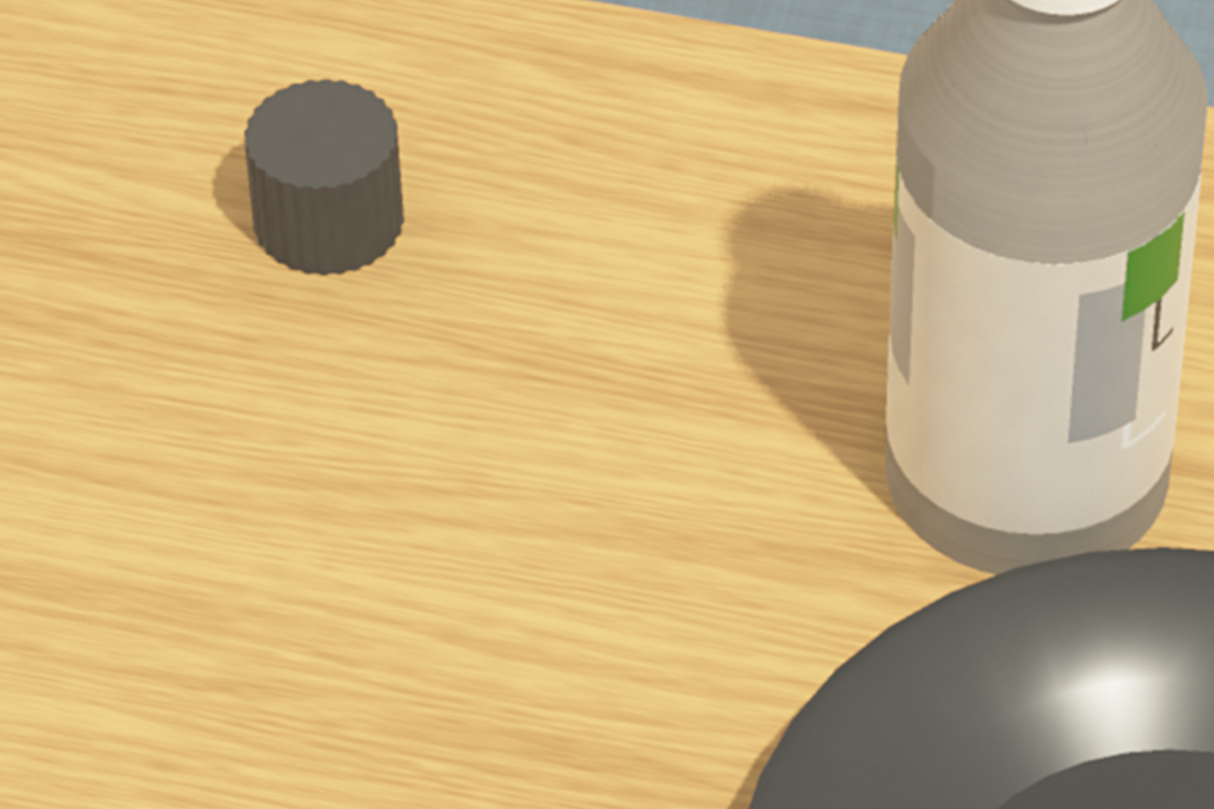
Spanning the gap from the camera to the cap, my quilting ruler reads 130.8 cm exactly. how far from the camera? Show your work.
Distance: about 130.8 cm, as given
There's nothing to calculate: the depth is 130.8 cm.
